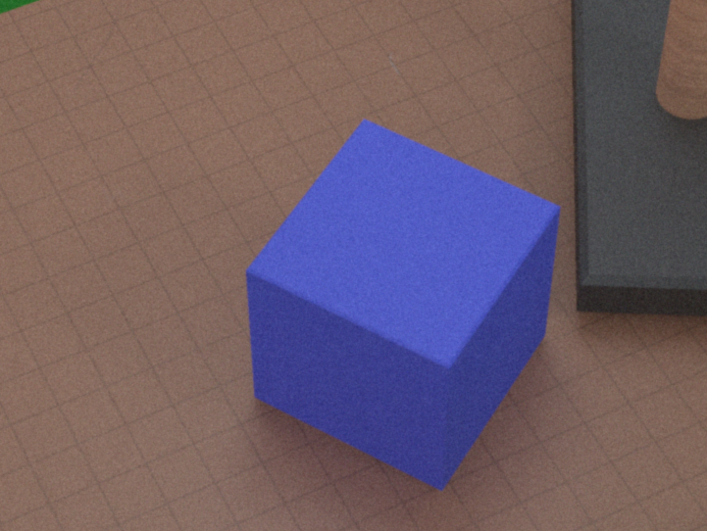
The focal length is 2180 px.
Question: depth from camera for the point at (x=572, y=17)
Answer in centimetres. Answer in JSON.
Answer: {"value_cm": 59.6}

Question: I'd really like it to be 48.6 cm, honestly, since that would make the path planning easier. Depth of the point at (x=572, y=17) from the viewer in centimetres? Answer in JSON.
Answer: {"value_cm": 59.6}

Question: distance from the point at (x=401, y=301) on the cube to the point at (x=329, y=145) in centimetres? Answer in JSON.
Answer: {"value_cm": 10.5}

